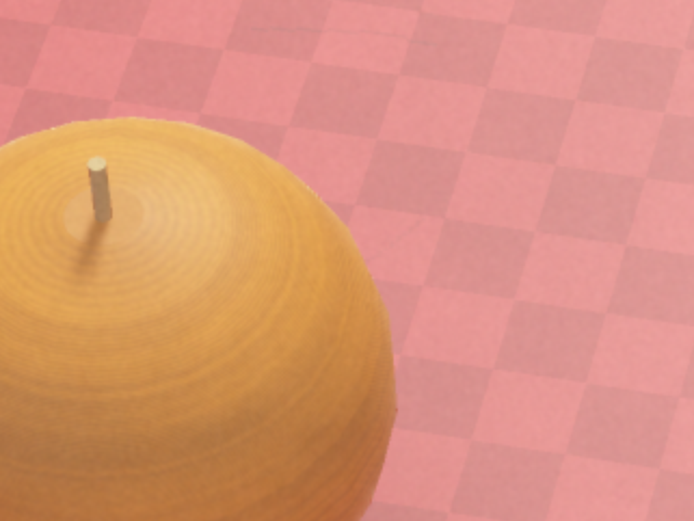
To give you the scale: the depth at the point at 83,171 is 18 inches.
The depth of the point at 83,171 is 18 inches.
